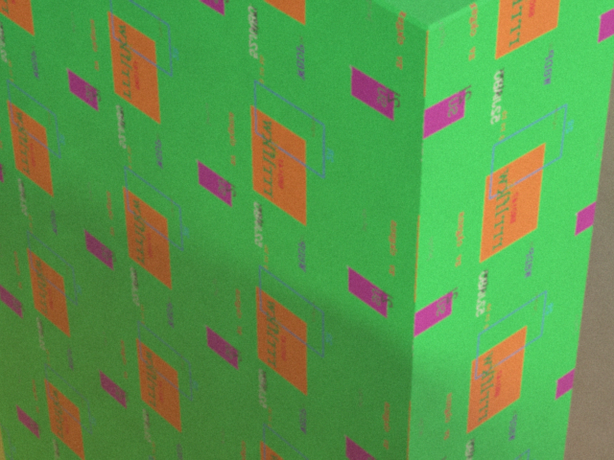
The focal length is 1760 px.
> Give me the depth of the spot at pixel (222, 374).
444 millimeters
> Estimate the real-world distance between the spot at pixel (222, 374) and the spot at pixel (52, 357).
97 millimeters
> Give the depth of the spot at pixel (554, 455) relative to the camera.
442 millimeters
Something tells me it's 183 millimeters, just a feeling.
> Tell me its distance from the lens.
442 millimeters
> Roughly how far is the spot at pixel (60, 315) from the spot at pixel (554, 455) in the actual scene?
151 millimeters
